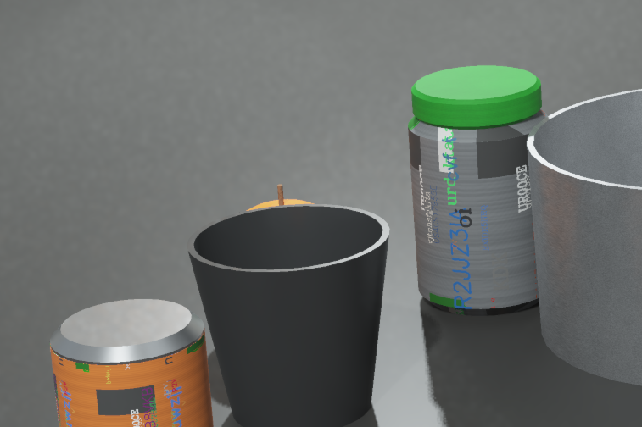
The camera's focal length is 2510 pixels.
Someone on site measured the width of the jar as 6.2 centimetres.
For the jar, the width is 6.2 centimetres.
